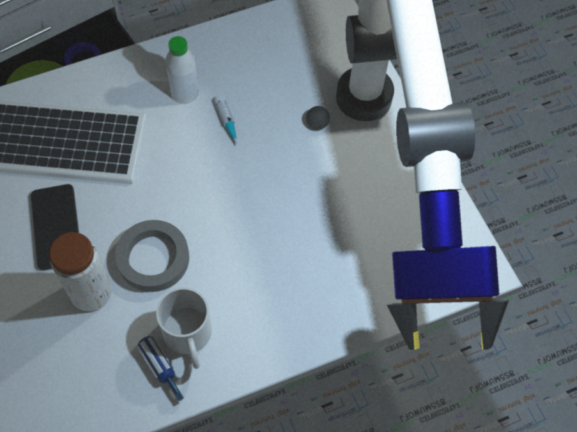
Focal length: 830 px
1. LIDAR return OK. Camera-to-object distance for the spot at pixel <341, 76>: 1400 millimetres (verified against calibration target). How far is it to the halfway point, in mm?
700 mm
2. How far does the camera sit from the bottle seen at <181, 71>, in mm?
1327 mm
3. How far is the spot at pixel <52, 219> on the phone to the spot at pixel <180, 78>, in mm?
306 mm
